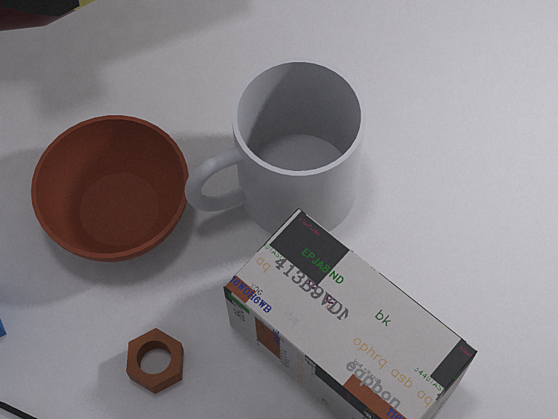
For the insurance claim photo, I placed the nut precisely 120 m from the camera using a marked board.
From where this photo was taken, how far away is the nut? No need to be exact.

I think there's been a mix-up: it looks like 0.64 m, not 120 m.

